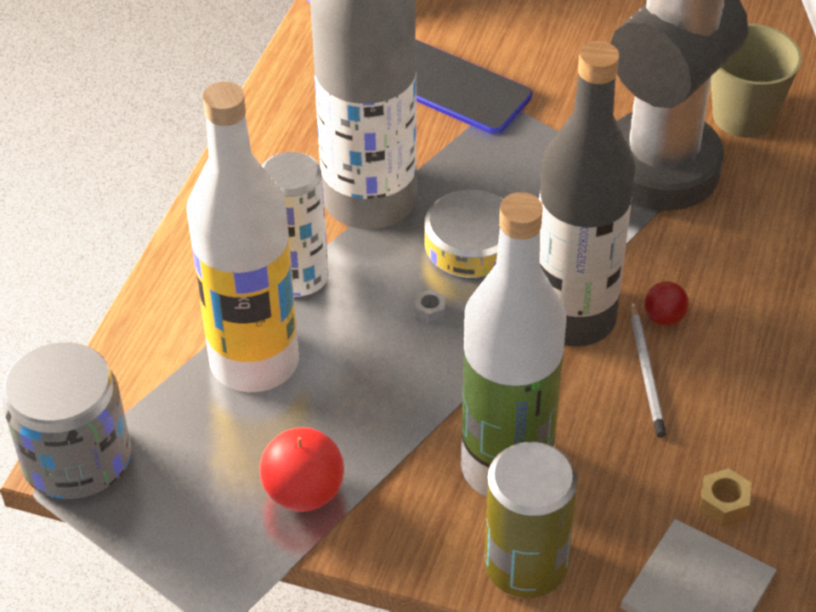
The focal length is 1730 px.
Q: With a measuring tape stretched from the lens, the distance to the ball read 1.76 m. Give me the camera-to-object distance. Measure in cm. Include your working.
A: Depth = 176.0 cm (your figure)
No estimate is needed, so the answer is 176.0 cm.
